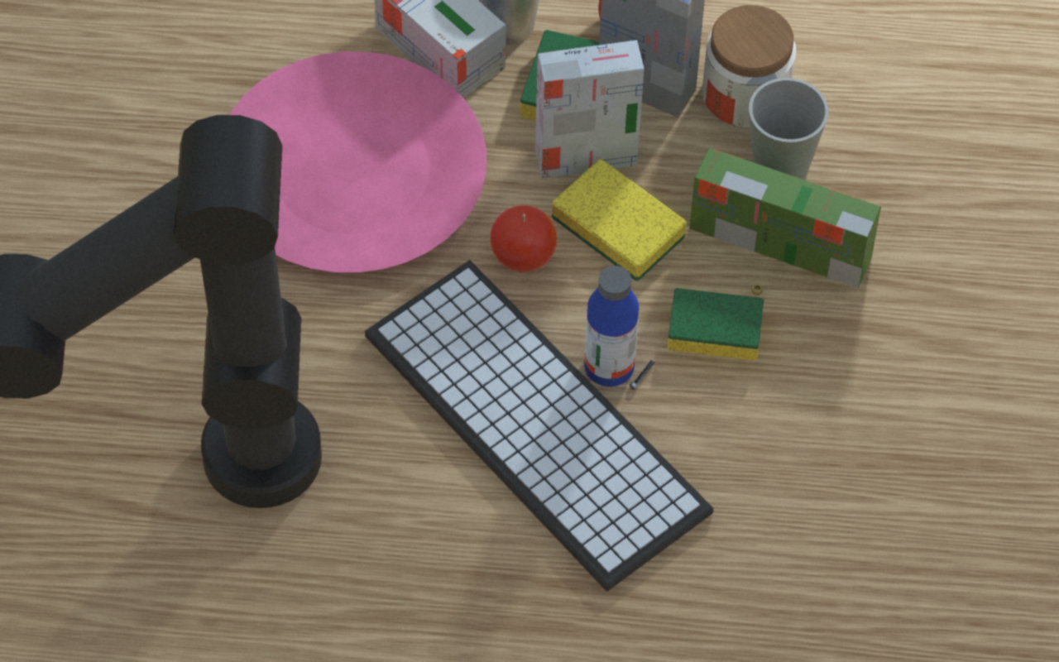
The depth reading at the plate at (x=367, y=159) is 3.23 m.
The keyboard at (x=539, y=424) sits 3.05 m from the camera.
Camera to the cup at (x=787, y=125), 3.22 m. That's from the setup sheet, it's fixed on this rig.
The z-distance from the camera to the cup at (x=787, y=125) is 3.22 m.
